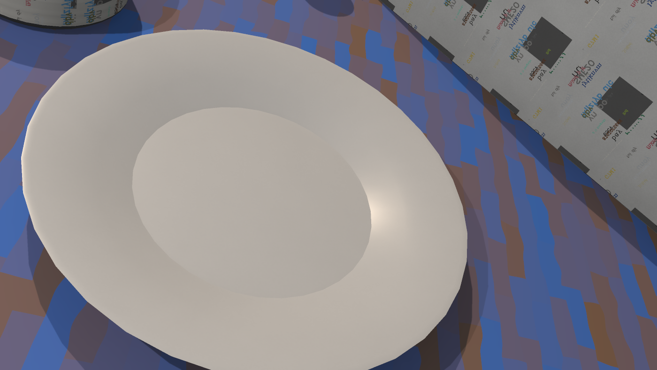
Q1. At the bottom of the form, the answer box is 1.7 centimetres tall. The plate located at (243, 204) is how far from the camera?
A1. Roughly 27.9 centimetres.

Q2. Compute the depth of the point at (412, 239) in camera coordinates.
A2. Roughly 29 centimetres.

